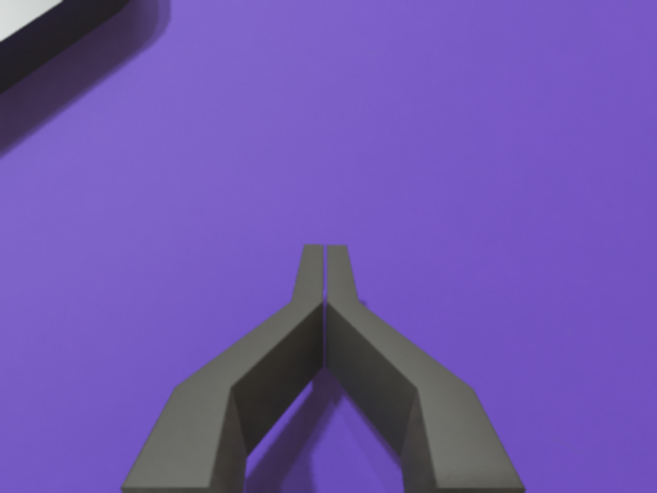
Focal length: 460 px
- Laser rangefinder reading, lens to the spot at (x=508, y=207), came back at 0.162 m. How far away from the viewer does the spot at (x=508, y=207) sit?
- 0.162 m, going by the figure you gave.
